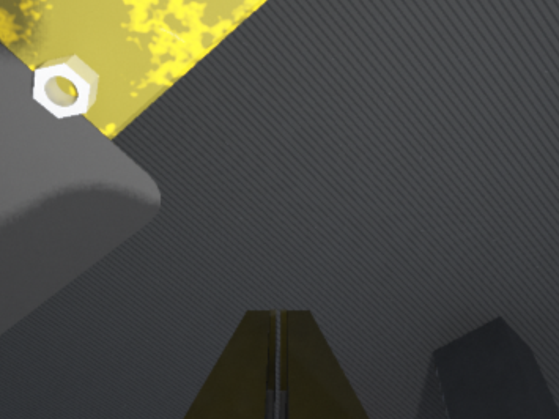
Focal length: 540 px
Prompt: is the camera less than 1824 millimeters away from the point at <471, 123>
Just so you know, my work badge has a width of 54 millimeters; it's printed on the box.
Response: yes

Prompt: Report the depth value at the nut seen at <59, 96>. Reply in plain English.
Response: The range from the camera to the nut seen at <59, 96> is 199 millimeters.

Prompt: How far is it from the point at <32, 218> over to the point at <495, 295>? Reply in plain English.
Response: The Euclidean distance from the point at <32, 218> to the point at <495, 295> measures 1491 millimeters.

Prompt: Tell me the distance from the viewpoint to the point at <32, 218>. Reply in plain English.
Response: Seen from the camera, the point at <32, 218> lies at a depth of 239 millimeters.

